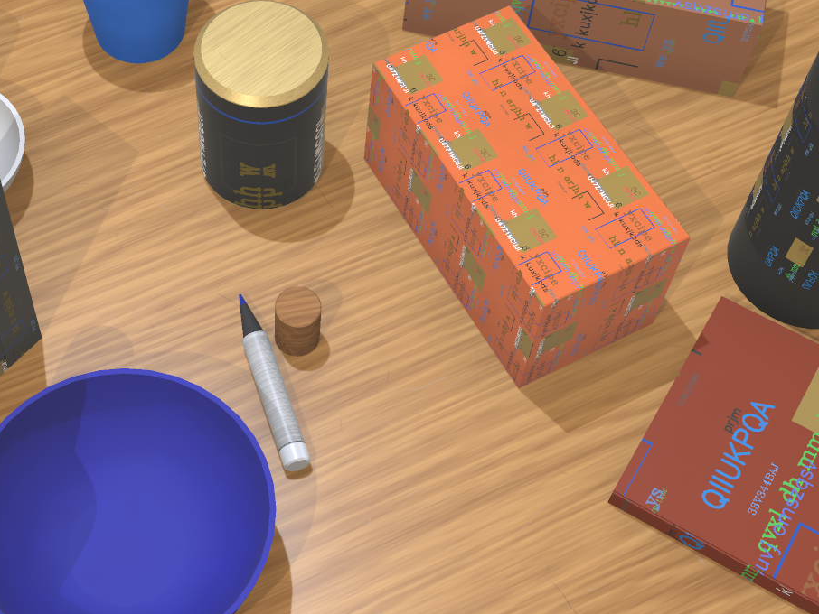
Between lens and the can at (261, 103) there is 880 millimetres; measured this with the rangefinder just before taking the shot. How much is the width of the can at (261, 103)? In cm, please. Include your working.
Distance from the camera = 88.0 cm, as given
Edges: (197, 105), (325, 105)
Size in pixels = 325 − 197 = 128 px
Focal length ≈ 1570 px
Real size = distance from the camera × size in pixels / focal length = 88.0 × 128 / 1570 = 7.2 cm
